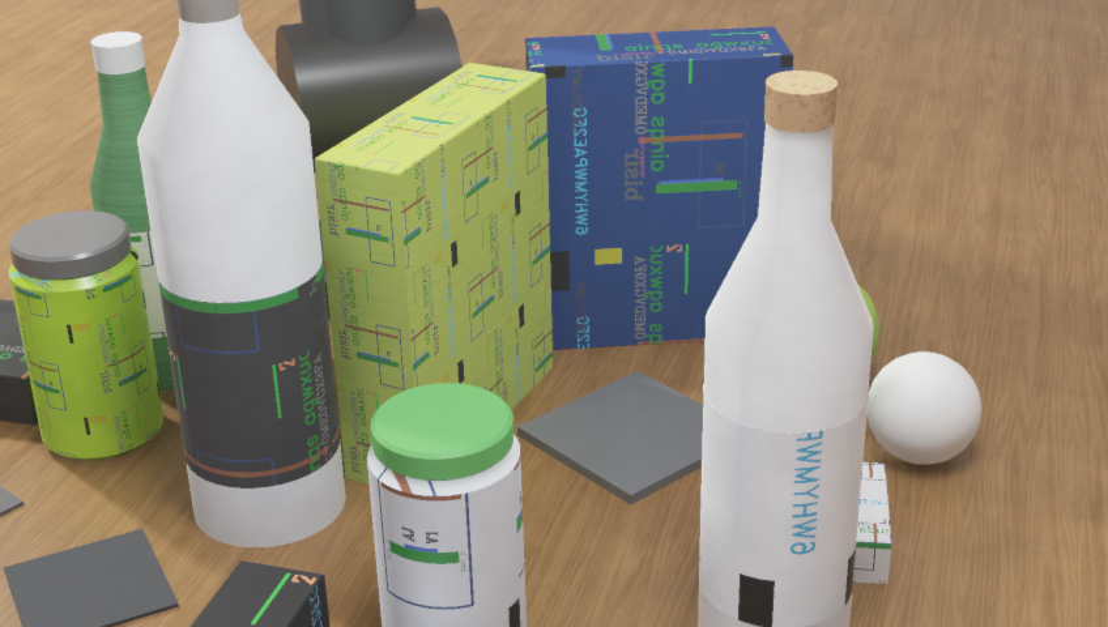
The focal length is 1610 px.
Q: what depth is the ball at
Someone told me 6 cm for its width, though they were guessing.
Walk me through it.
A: Real size ~ 6.5 cm
Edges: (883, 368), (963, 448)
Apparent size = sqrt((963 - 883)**2 + (448 - 368)**2) = 113 px
Distance from the camera = focal length * real size / apparent size = 1610 * 6.5 / 113 = 92.6 cm
